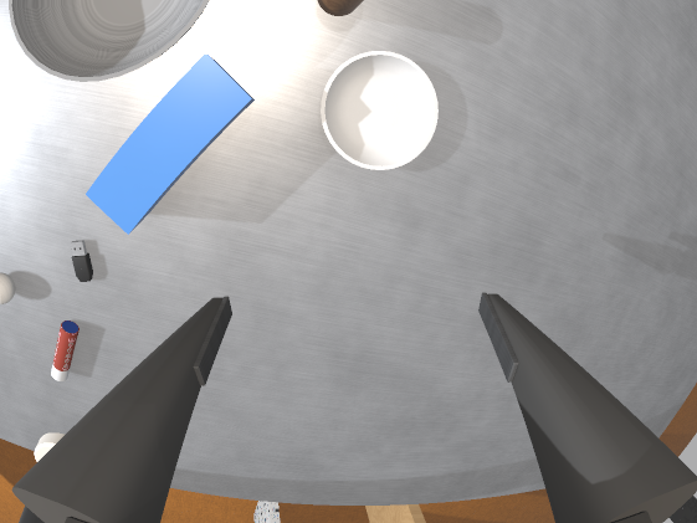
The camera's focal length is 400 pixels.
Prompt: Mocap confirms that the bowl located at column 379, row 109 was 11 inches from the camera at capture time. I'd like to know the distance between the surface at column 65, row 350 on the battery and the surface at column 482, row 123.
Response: About 16.3 inches

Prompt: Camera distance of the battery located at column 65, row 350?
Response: About 11.3 inches

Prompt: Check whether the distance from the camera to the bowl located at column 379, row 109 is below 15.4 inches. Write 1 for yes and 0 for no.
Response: 1

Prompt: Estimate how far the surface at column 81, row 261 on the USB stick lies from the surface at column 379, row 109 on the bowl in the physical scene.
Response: About 10.4 inches

